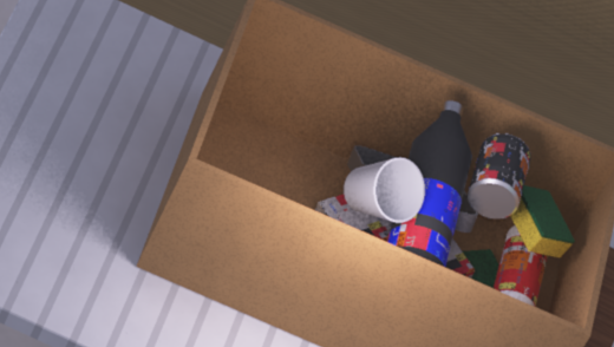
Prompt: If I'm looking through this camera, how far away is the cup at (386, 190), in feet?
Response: 15.3

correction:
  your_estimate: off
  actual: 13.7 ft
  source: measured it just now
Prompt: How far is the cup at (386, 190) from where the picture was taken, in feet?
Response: 13.7

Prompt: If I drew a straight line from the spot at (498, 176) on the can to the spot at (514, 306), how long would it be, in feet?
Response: 0.7

